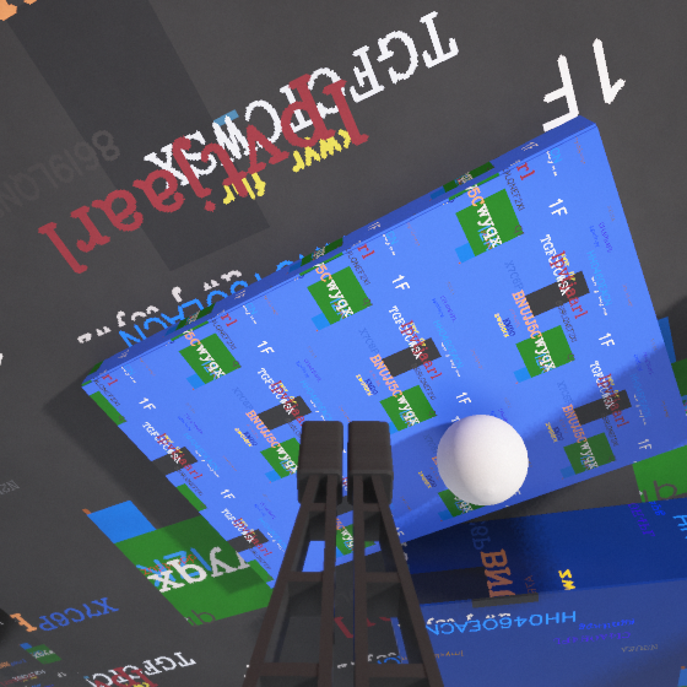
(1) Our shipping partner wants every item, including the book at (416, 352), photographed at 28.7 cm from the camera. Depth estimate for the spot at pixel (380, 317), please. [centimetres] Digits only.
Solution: 24.5
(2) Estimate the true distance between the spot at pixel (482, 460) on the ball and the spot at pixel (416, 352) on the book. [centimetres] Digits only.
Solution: 5.3
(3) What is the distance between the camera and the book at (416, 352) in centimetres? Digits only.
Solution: 25.4
